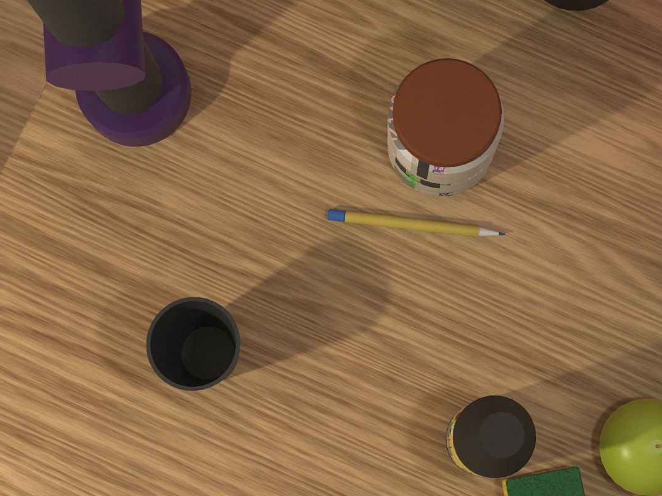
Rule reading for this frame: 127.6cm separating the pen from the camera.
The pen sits 127.6cm from the camera.
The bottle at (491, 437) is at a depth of 105.6cm.
